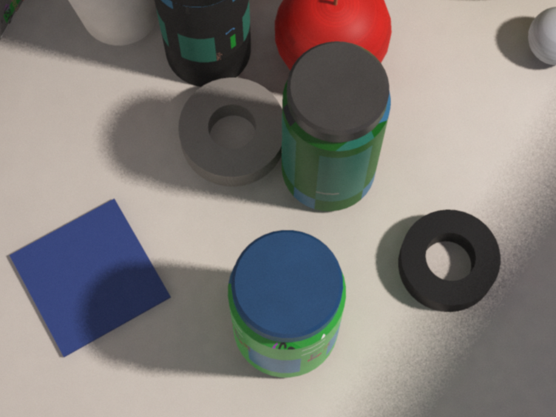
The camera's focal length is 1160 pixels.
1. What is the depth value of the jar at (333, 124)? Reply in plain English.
Maybe 25.4 inches.
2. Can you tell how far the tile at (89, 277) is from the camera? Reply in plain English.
Estimated at 29.7 inches.
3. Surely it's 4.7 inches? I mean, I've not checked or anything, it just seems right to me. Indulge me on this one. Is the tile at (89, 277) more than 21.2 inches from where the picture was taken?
Yes
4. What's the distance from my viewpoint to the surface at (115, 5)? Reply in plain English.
I'd say 29.1 inches.
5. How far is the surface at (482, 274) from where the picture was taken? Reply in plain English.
The depth is 29.1 inches.
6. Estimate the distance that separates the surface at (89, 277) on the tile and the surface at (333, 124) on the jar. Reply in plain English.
roughly 8.2 inches
